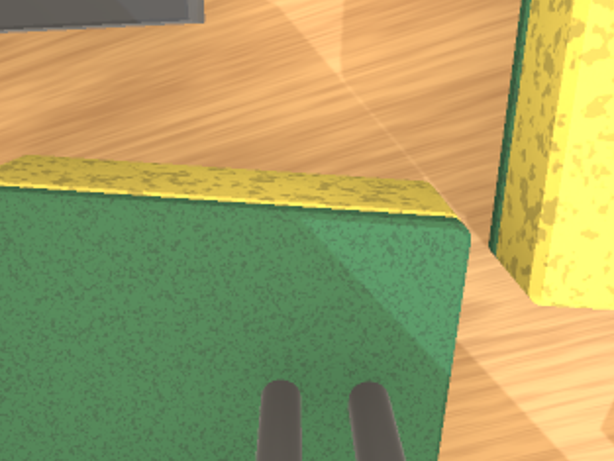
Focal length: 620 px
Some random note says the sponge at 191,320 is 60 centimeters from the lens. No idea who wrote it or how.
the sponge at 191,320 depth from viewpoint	12 centimeters.
